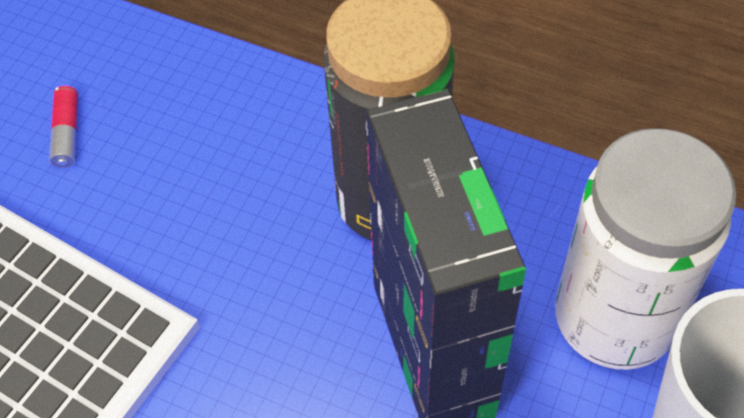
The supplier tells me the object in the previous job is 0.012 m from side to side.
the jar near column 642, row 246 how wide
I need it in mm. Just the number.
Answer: 62
